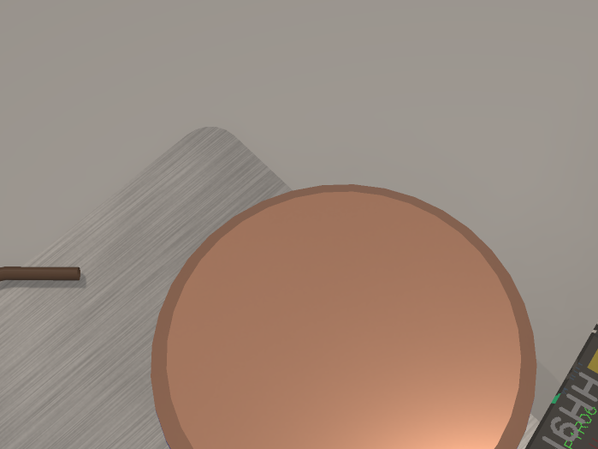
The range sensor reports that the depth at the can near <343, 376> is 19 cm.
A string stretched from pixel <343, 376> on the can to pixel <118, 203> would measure 7 cm.
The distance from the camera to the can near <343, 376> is 19 cm.
